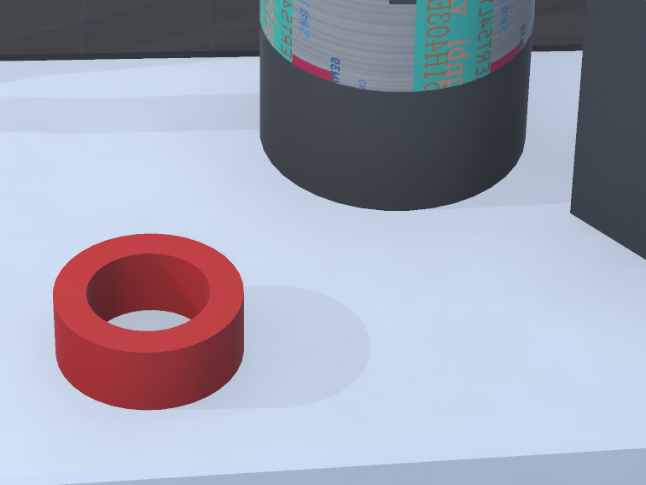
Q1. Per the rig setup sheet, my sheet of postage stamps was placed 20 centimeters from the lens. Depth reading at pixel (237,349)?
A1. approx. 79.2 centimeters

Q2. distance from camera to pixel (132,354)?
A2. approx. 77.2 centimeters

